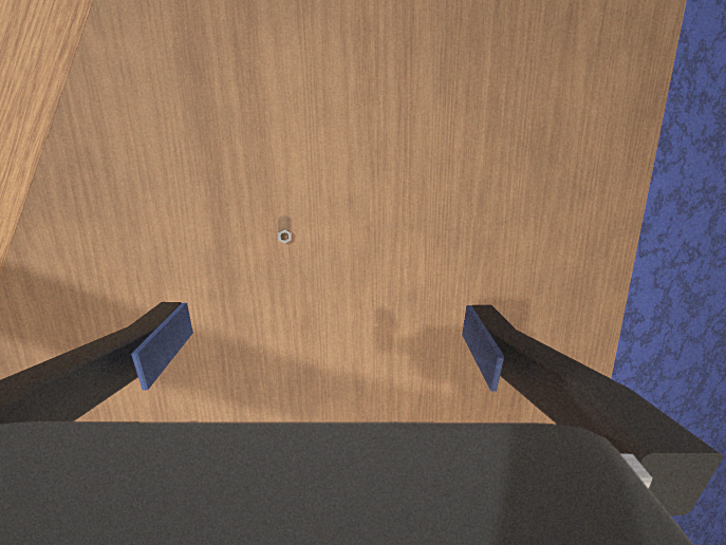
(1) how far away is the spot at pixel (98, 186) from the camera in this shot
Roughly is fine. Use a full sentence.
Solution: The spot at pixel (98, 186) has a depth from the camera of 30cm.
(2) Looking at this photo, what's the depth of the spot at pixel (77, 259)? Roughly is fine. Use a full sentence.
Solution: The camera sees the spot at pixel (77, 259) at a depth of 30cm.
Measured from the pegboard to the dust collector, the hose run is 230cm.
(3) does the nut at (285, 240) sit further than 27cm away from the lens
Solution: Yep.
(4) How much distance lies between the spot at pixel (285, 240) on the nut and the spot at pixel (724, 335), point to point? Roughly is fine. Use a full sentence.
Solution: Taking depth into account, the spot at pixel (285, 240) on the nut and the spot at pixel (724, 335) are 243cm apart.
